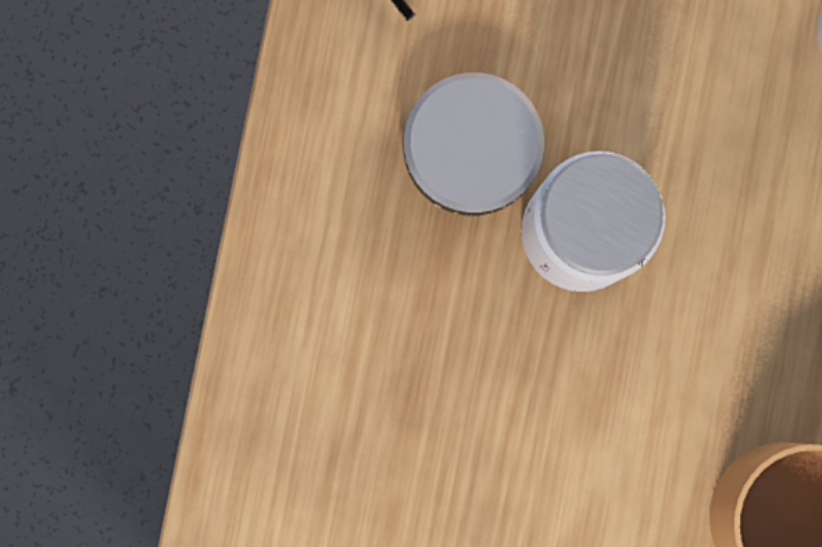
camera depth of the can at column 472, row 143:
1.5 m
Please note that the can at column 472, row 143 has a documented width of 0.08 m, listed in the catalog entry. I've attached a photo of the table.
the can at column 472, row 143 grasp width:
0.08 m
